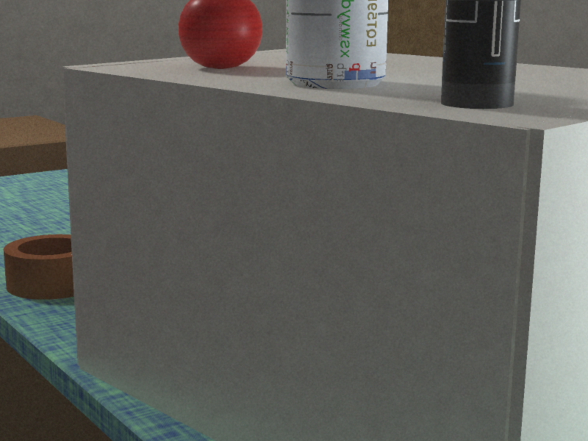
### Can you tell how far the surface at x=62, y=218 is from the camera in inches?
58.1 inches

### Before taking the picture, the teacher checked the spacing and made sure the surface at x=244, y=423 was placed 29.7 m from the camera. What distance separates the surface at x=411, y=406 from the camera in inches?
24.7 inches

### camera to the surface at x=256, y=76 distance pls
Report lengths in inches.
31 inches

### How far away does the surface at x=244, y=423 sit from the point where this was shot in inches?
I think there's been a mix-up: it looks like 29.7 inches, not 29.7 m.

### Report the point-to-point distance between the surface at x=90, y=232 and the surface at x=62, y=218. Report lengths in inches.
24.8 inches

